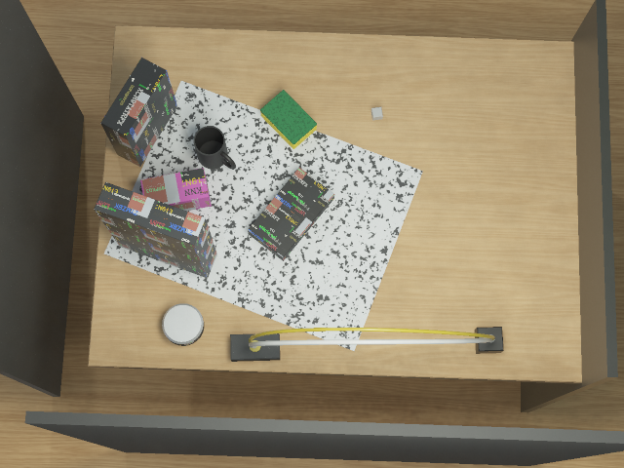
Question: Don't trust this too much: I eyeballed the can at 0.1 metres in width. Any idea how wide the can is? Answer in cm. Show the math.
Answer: Depth ~ 229.1 cm
Endpoints: (168, 339), (197, 310)
Span in the image = sqrt((197 - 168)**2 + (339 - 310)**2) = 41 px
Focal length ~ 1110 px
True span = depth * span in the image / focal length = 229.1 * 41 / 1110 = 8.5 cm
